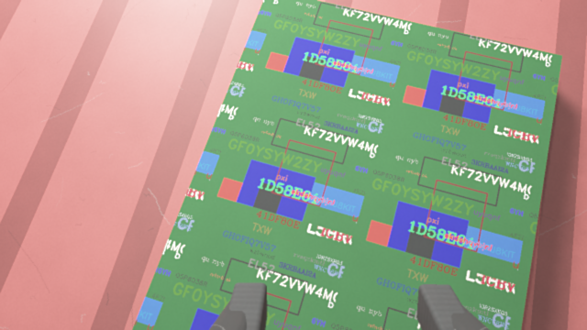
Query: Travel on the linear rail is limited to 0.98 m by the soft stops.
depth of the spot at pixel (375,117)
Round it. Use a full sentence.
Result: Relative to the camera, the spot at pixel (375,117) sits at a depth of 0.21 m.
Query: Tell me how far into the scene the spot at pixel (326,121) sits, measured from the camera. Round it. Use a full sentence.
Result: The range from the camera to the spot at pixel (326,121) is 0.21 m.
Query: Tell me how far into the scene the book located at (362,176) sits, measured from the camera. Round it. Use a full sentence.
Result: In camera coordinates, the book located at (362,176) has a depth of 0.2 m.
